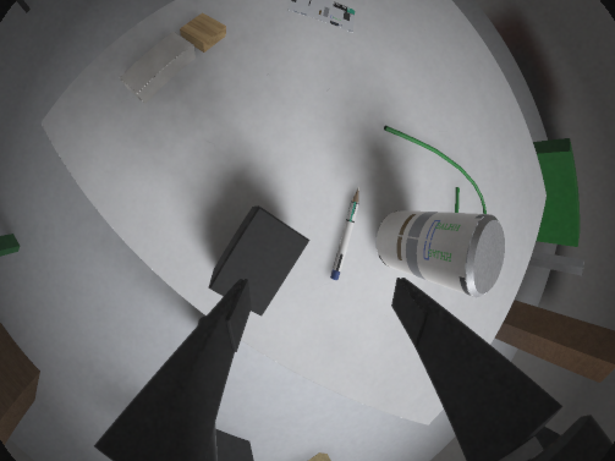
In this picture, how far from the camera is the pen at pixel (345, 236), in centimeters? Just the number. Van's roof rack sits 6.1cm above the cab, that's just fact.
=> 22.3
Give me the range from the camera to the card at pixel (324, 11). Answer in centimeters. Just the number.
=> 19.9
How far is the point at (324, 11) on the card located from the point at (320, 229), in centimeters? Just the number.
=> 27.6
